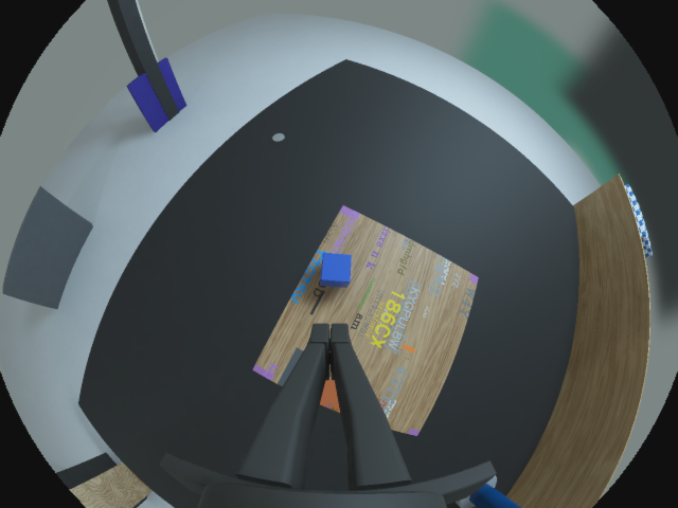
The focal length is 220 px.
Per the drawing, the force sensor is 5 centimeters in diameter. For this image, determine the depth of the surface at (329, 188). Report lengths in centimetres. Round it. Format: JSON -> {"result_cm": 35}
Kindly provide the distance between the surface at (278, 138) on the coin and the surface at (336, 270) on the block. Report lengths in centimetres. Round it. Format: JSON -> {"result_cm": 29}
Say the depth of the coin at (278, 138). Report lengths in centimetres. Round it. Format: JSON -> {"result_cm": 38}
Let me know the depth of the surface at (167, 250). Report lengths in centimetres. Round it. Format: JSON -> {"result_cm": 29}
